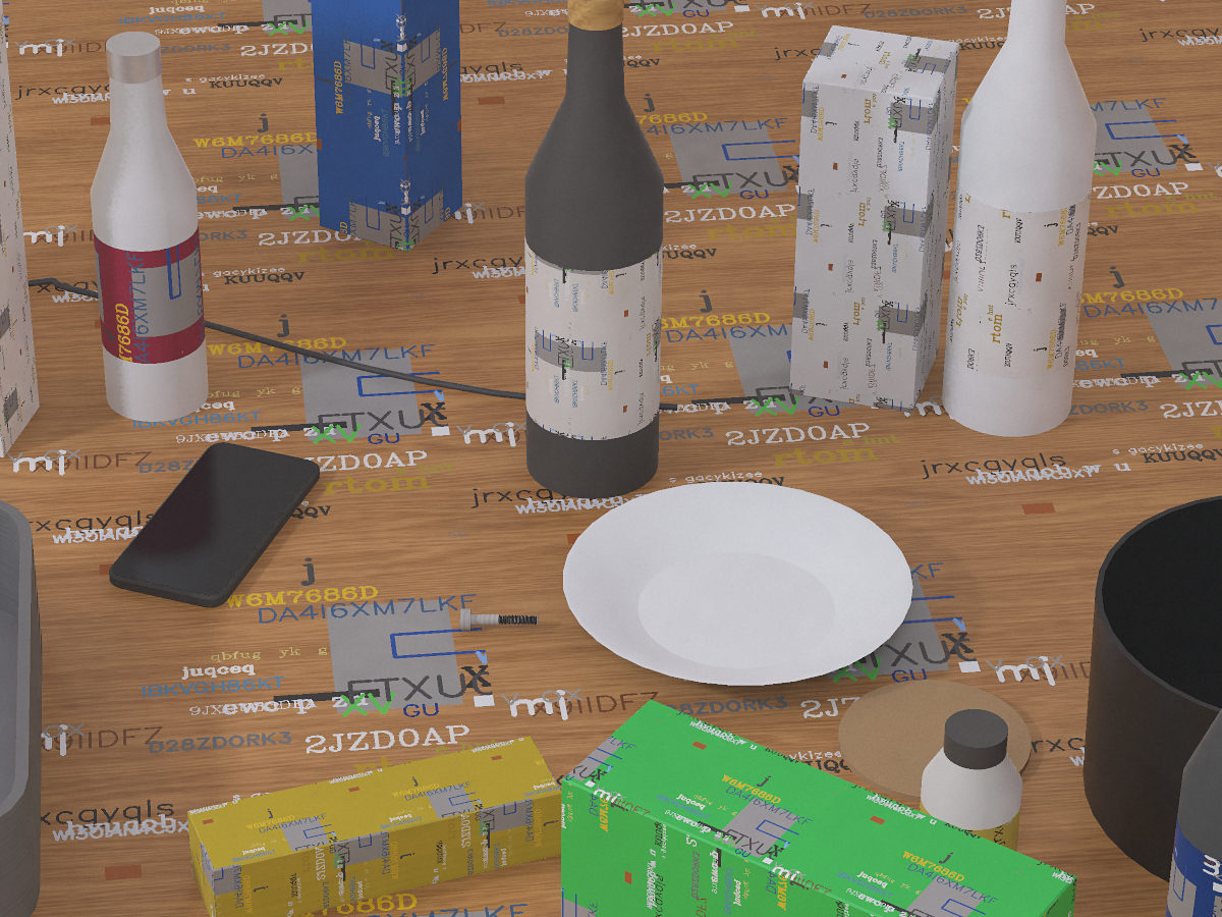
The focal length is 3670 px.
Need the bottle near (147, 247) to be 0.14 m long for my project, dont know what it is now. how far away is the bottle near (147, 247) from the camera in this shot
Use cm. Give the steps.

Real size ≈ 23.6 cm
Opposite edges: (132, 31), (158, 421)
Size in pixels = √((158 − 132)² + (421 − 31)²) = 391 px
Depth = focal length × real size / size in pixels = 3670 × 23.6 / 391 = 221.5 cm
